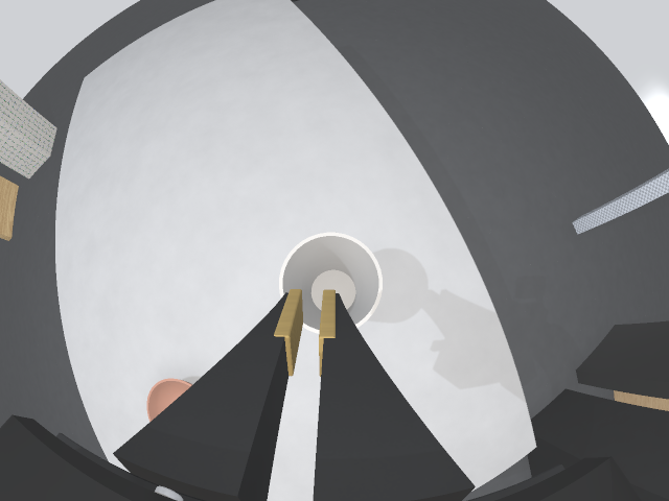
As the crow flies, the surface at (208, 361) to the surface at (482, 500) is 32.9 centimetres.
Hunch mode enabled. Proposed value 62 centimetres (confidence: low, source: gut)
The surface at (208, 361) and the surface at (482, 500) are 32.9 centimetres apart.
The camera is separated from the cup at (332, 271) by 30.8 centimetres.
